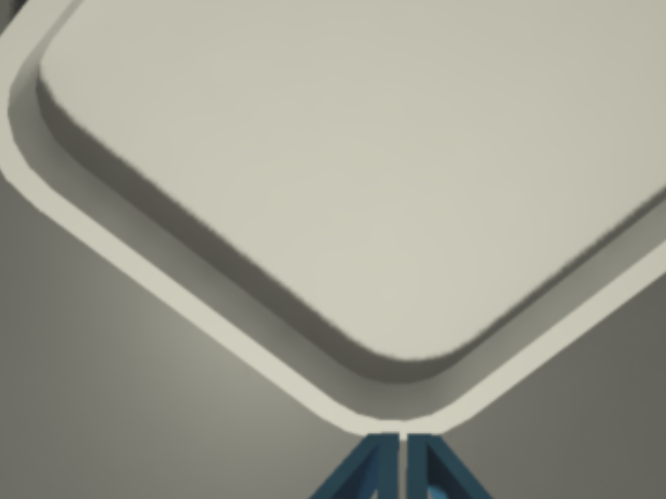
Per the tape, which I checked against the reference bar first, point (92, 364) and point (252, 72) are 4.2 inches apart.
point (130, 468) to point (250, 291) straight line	3.2 inches.
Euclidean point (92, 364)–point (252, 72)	4.2 inches.
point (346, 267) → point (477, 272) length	1.4 inches.
